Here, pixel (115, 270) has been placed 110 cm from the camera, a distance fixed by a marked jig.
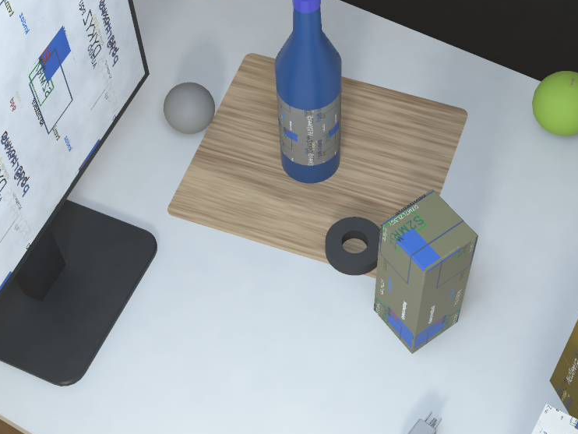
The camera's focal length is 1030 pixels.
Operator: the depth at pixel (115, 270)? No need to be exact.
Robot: 110 cm.
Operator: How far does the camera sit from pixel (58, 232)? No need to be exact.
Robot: Approx. 113 cm.
